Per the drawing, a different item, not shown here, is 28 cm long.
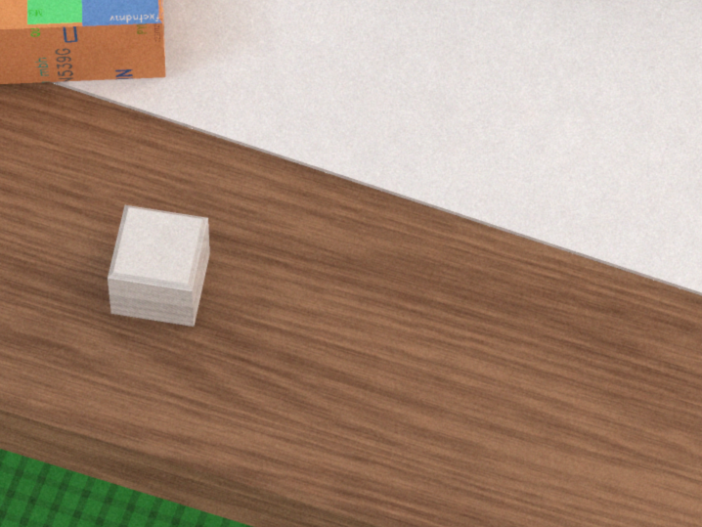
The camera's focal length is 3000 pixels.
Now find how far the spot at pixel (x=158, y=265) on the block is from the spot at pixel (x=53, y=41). About 7 cm apart.
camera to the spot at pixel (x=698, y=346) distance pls Estimated at 76 cm.
